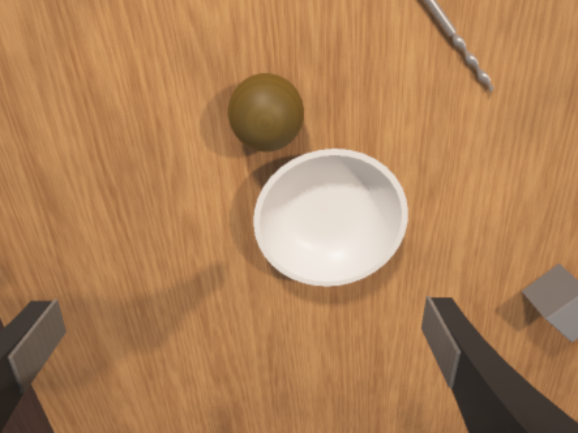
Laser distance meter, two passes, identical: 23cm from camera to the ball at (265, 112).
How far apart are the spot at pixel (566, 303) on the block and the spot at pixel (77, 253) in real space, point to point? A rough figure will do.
36cm
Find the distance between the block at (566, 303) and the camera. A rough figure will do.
31cm
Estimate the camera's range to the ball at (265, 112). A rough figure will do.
23cm
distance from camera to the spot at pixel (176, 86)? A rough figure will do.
27cm
